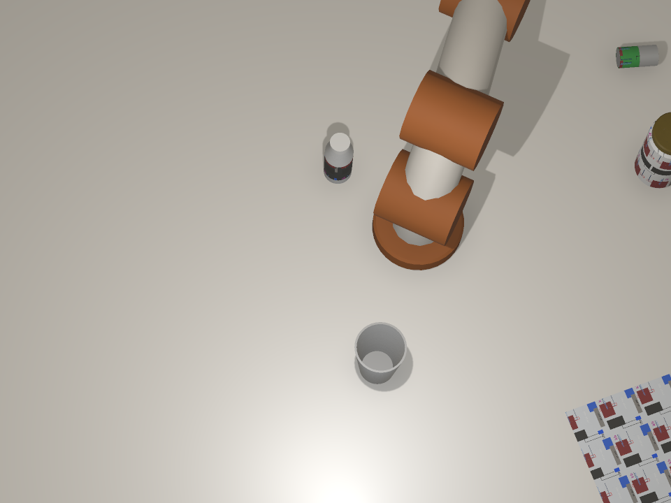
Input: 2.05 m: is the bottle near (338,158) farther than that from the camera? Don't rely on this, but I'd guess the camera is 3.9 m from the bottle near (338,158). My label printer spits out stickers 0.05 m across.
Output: Yep.
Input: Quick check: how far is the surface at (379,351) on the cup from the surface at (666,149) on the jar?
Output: 0.52 m.
